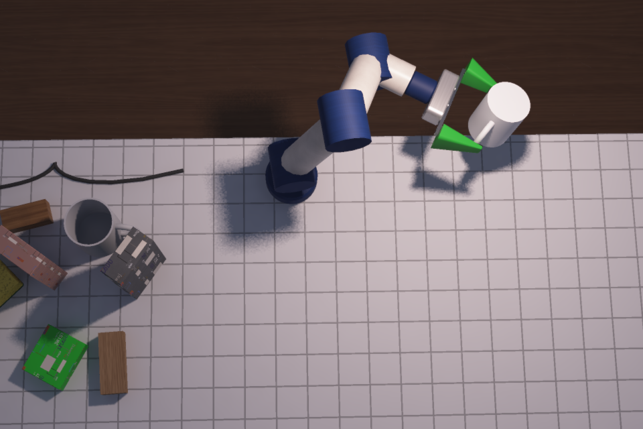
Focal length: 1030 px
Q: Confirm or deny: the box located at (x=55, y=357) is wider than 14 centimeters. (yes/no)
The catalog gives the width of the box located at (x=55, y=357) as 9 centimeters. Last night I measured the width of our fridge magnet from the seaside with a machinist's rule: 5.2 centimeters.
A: no
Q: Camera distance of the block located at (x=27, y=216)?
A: The depth is 206 centimeters.
